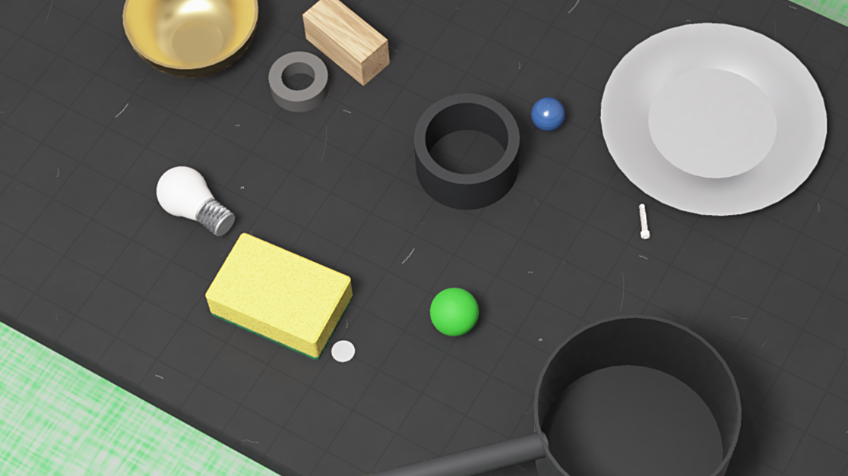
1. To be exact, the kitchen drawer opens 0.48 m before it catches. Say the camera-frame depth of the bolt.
Approximately 1.75 m.
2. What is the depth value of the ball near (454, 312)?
Approximately 1.67 m.
